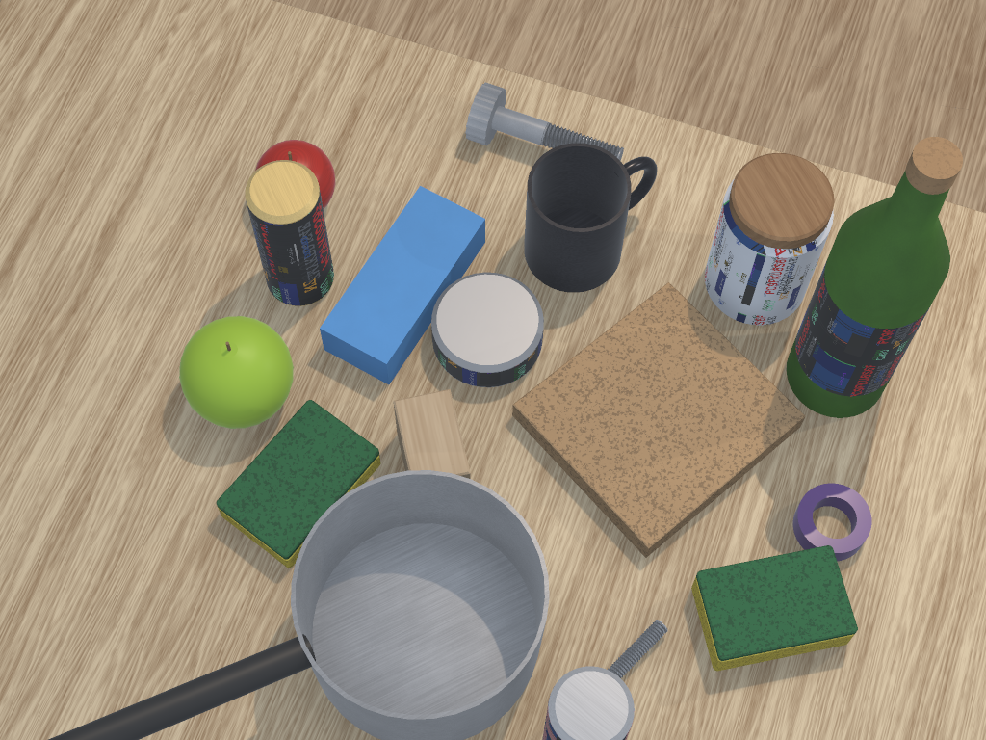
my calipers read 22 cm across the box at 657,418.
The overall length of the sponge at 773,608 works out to 14 cm.
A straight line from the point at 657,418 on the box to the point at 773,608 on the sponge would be 22.4 cm long.
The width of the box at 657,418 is 22 cm.
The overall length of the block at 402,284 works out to 20.4 cm.
